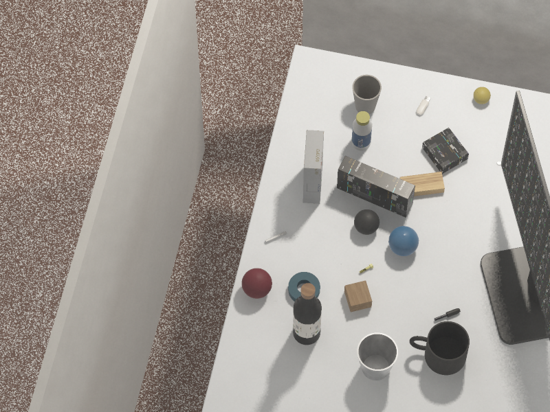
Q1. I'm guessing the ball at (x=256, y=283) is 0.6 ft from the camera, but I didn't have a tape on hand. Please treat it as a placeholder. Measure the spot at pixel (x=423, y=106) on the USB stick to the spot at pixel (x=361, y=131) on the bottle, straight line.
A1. 0.6 ft.

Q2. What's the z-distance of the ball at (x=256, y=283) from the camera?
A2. 15.1 ft.

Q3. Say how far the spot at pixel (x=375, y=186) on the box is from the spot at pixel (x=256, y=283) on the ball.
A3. 1.1 ft.

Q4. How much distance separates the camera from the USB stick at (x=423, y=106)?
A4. 15.9 ft.

